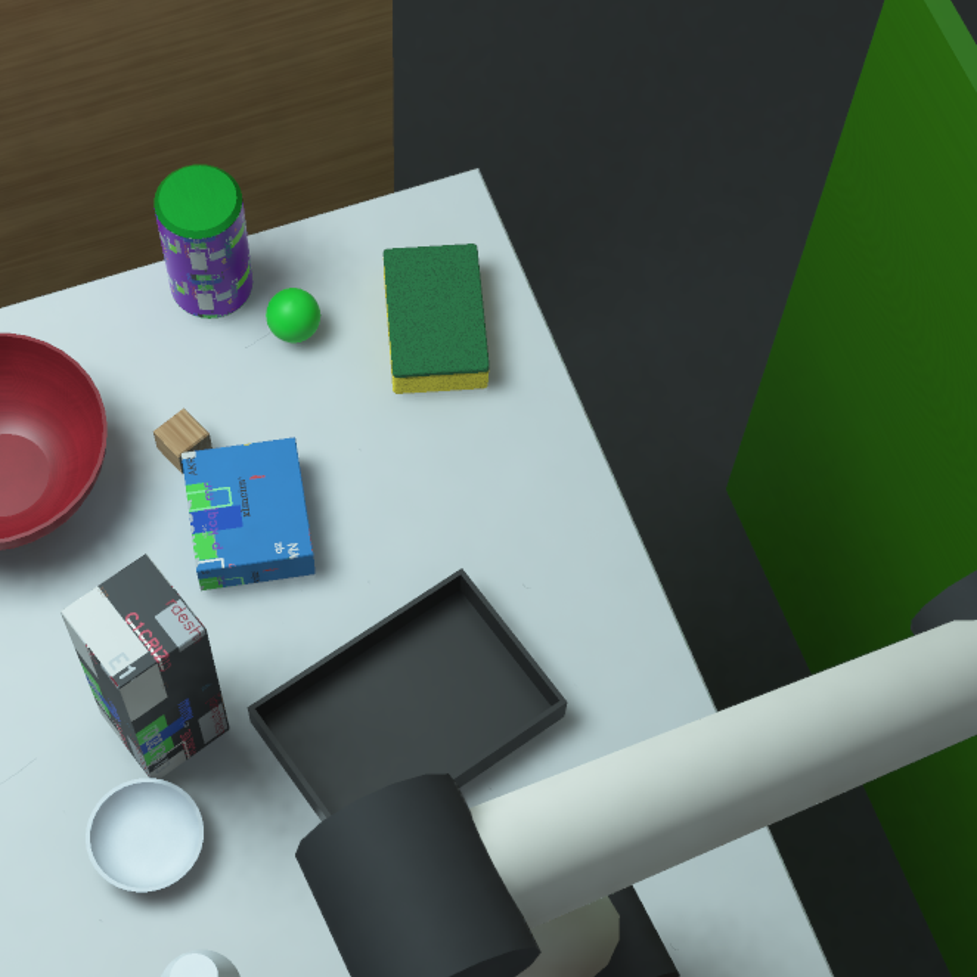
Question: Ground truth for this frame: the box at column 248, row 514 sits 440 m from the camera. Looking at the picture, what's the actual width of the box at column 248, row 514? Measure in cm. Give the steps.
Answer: 440 m can't be right, so I'll go by the picture.
Distance from the camera ~ 150.2 cm
Edges: (191, 521), (305, 505)
Apparent size = sqrt((305 - 191)**2 + (521 - 505)**2) = 115 px
Focal length ~ 2030 px
Physical size = distance from the camera * apparent size / focal length = 150.2 * 115 / 2030 = 8.5 cm
